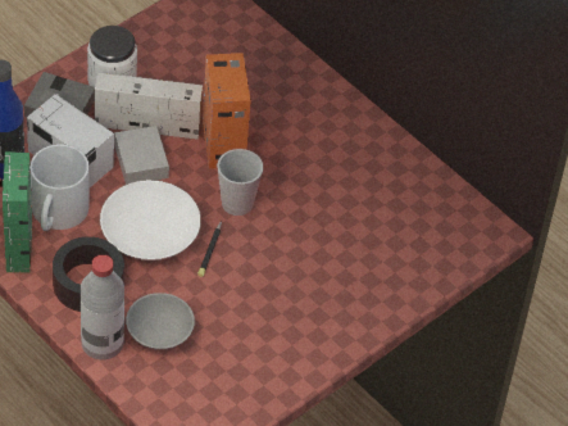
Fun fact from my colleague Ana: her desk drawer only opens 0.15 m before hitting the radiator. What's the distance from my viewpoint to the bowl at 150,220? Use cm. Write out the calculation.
Real span ≈ 15.2 cm
Endpoints: (100, 220), (199, 220)
Span in the image = 199 − 100 = 99 px
Focal length ≈ 2170 px
Distance = focal length × real span ÷ span in the image = 2170 × 15.2 ÷ 99 = 333.2 cm
